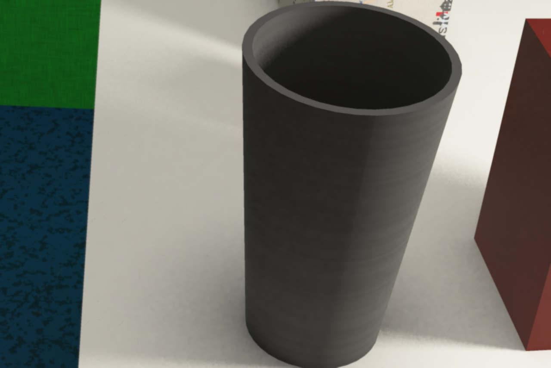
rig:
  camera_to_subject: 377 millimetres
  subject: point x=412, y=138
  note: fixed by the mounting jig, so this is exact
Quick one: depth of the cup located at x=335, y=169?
Approx. 378 millimetres
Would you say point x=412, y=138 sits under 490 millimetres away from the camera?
Yes
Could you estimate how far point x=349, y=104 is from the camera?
Approx. 432 millimetres
